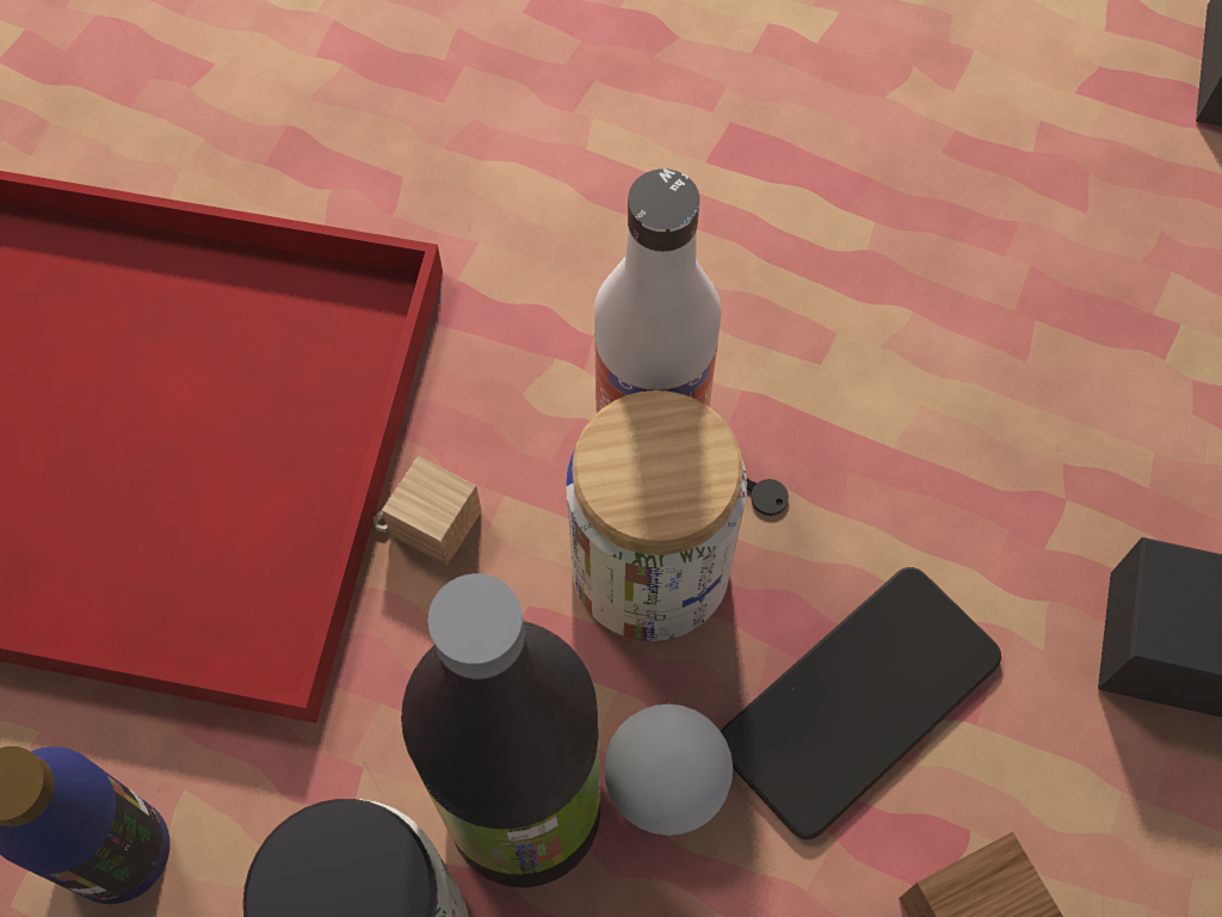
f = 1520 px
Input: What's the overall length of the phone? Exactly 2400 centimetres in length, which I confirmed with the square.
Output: Roughly 14.6 centimetres. The 2400 centimetres figure must have the wrong number or unit.
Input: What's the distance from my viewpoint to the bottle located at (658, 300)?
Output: It's 67.7 centimetres away.
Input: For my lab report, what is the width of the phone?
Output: 6.9 centimetres
